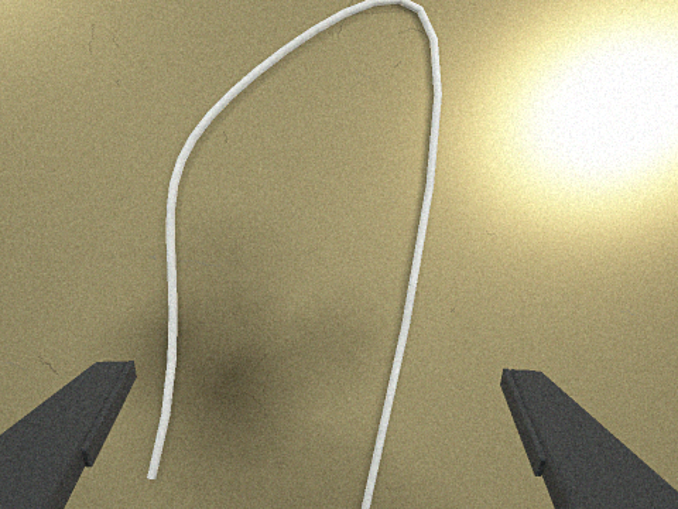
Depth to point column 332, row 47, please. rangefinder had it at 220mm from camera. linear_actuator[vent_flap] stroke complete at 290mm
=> 220mm
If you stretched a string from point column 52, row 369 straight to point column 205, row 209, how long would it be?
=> Approximately 79mm
